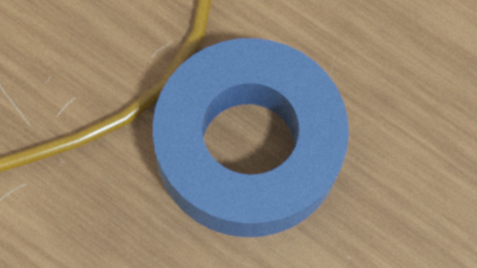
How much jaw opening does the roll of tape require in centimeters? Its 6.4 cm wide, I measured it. 6.4 cm
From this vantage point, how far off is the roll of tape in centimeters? 32.4 cm
